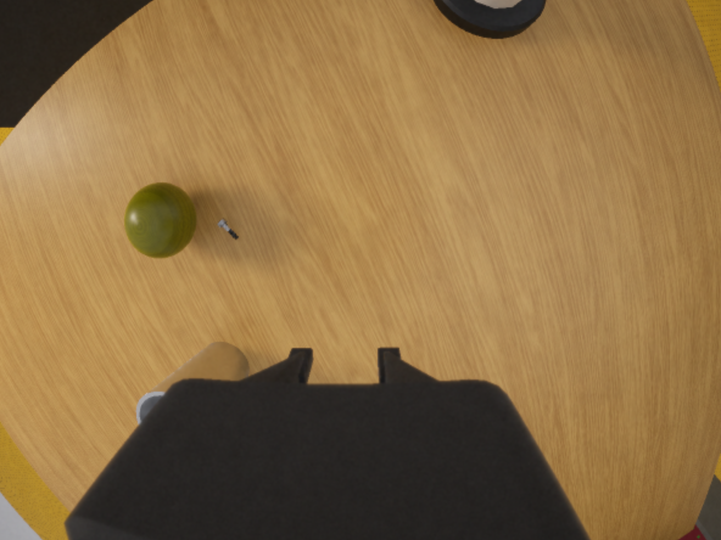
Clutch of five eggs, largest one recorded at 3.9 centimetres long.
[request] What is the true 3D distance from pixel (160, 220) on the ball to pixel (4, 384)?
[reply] around 46.6 centimetres
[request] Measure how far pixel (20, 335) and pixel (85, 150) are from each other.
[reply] around 26.7 centimetres
